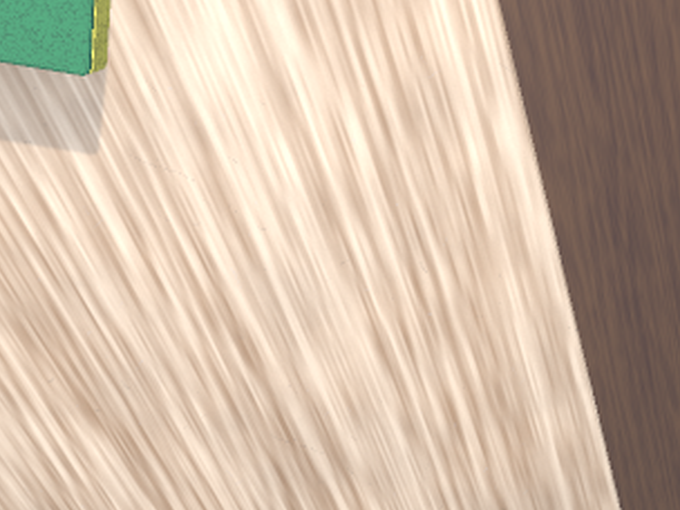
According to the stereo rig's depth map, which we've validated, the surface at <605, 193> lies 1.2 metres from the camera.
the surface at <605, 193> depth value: 1.2 metres.
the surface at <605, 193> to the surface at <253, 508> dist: 0.97 metres.
